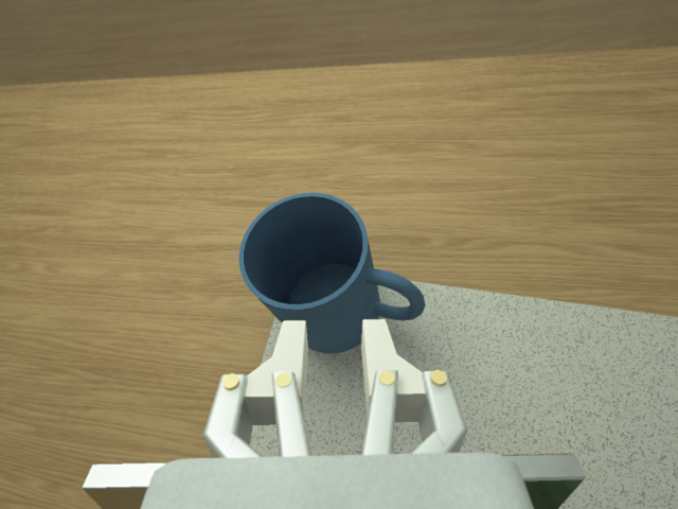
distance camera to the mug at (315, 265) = 34 centimeters
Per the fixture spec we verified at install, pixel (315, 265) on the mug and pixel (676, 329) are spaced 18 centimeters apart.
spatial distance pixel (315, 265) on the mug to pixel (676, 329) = 18 centimeters
